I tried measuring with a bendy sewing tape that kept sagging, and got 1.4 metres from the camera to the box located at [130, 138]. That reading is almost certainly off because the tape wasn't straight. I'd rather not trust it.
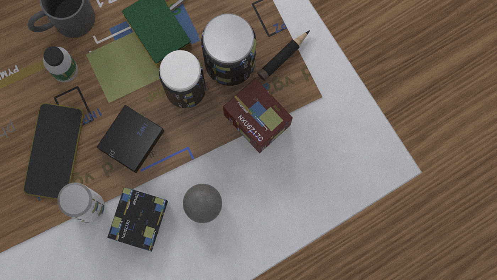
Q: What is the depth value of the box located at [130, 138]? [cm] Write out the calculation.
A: Actual size ≈ 8.0 cm
Edge pixels: (110, 125), (150, 151)
Apparent size = √((150 - 110)² + (151 - 125)²) = 48 px
Focal length ≈ 910 px
Depth = focal length × actual size / apparent size = 910 × 8.0 / 48 = 151.7 cm
